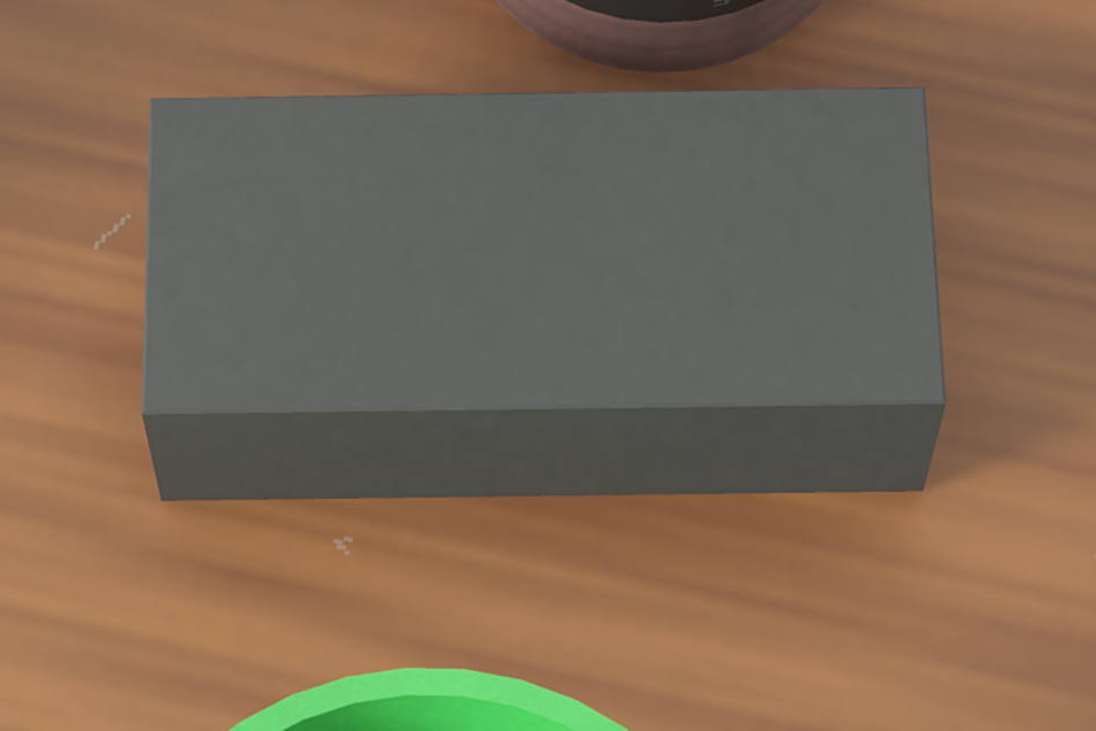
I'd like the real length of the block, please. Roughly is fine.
About 10 centimetres
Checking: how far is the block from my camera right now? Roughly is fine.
About 50 centimetres
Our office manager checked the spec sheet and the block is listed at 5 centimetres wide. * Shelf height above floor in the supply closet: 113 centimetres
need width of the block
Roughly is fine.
5 centimetres
